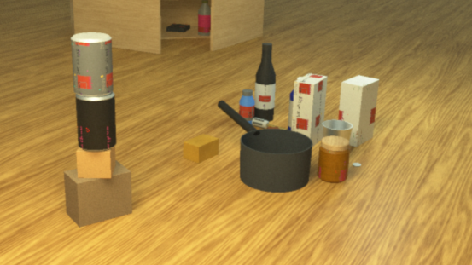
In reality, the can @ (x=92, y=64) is 7.1 centimeters wide.
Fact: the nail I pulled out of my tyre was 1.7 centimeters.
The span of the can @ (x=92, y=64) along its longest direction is 11.9 centimeters.
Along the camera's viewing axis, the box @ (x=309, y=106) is 167 centimeters out.
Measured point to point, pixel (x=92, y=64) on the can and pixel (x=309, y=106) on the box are 67 centimeters apart.
